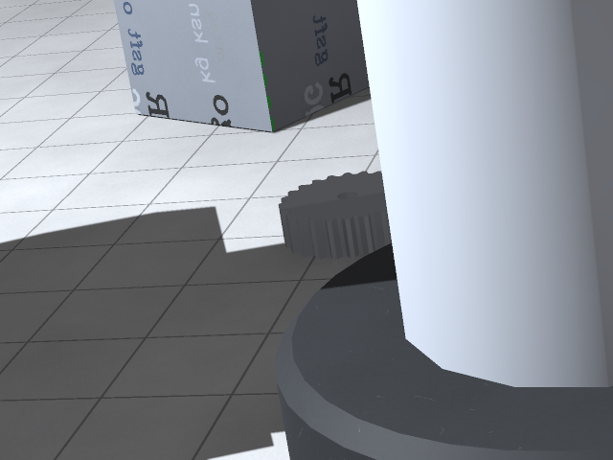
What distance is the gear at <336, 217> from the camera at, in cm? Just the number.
46.9
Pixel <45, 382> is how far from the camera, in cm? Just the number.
42.3
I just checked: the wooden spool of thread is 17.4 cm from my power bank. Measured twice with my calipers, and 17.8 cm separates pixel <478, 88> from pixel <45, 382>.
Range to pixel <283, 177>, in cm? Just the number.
54.4
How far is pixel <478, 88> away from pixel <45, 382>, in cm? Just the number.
17.8
